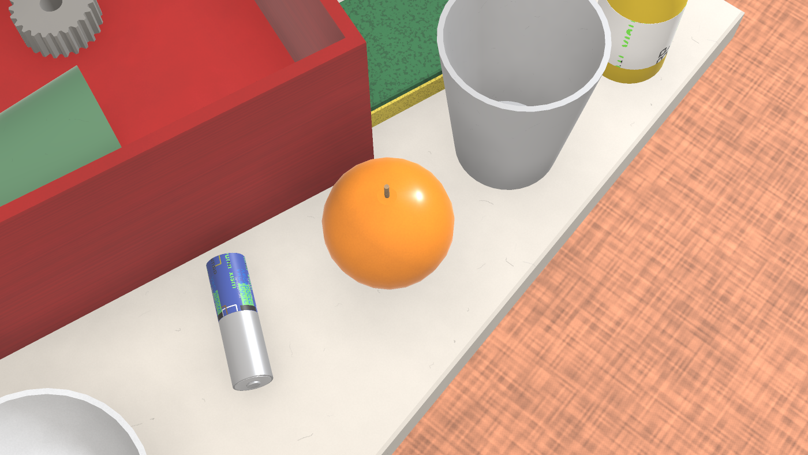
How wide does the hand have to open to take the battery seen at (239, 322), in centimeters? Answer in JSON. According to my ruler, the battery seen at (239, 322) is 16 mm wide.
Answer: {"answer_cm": 1.6}
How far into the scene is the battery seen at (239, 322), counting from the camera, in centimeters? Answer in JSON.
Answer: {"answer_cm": 41.7}
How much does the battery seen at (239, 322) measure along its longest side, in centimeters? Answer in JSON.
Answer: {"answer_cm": 5.7}
